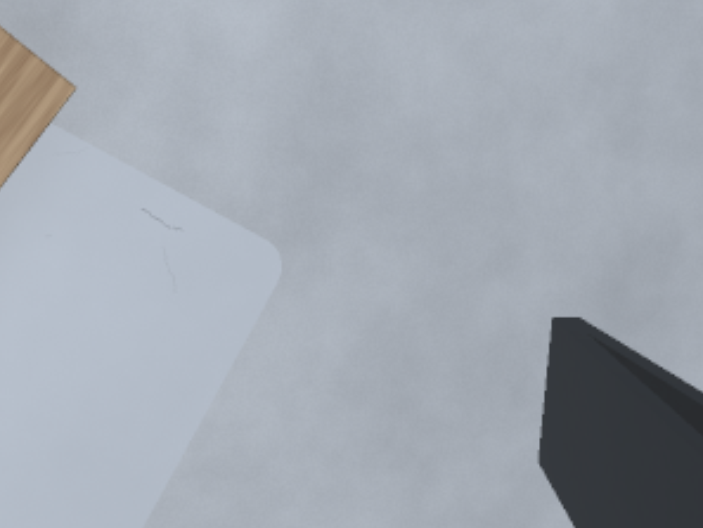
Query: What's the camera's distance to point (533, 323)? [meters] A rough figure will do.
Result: 0.4 metres
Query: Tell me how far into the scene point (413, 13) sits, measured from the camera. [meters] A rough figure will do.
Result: 0.35 metres
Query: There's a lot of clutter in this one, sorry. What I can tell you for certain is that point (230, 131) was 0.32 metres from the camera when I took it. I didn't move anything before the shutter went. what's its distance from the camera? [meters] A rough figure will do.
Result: 0.32 metres
